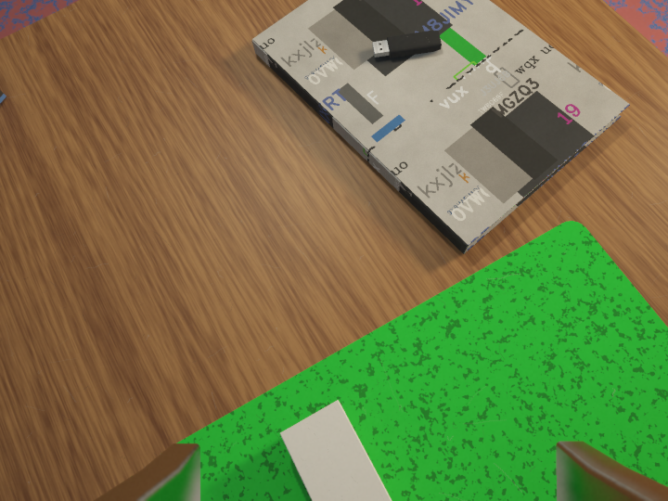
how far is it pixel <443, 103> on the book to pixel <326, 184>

About 10.9 centimetres.

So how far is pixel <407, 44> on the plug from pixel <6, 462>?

About 41.2 centimetres.

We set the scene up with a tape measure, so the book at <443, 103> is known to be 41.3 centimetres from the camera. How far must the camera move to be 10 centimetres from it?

31.3 centimetres.

